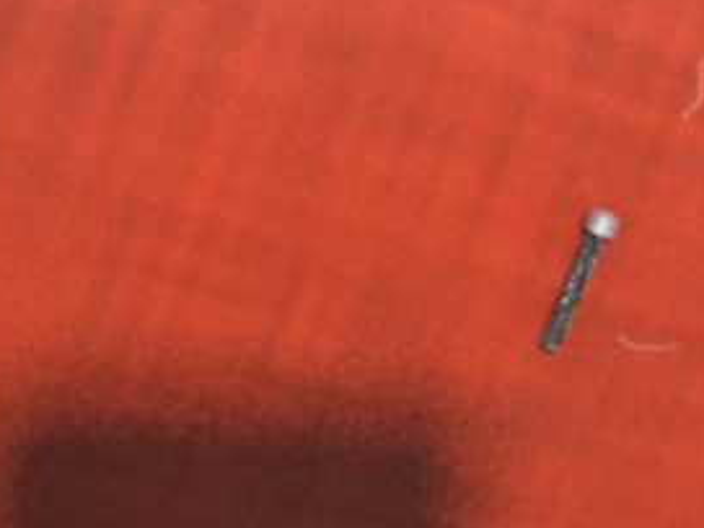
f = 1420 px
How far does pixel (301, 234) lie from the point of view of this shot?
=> It's roughly 19.4 centimetres from the lens.
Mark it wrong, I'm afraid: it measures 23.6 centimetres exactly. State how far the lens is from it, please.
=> 23.6 centimetres, going by the figure you gave.
